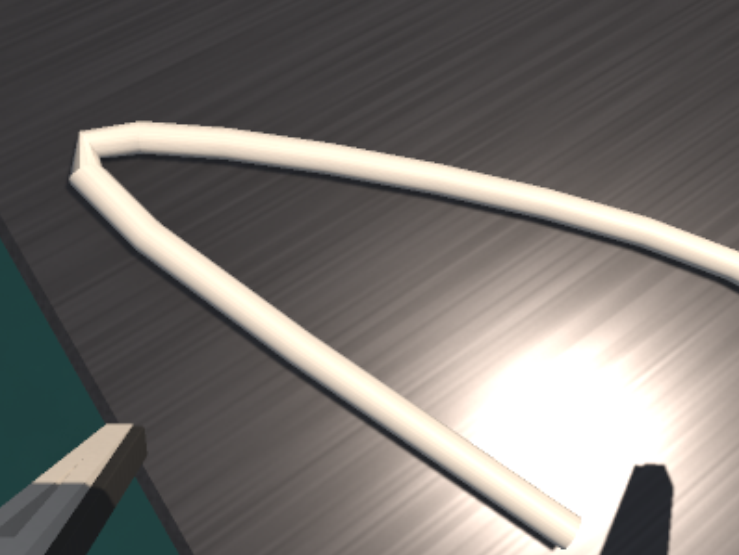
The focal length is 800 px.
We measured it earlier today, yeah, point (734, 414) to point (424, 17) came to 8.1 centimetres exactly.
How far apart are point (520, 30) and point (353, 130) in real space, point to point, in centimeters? 3.5
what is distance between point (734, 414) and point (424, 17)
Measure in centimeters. 8.1
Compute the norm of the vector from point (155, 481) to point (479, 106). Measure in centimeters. 7.4
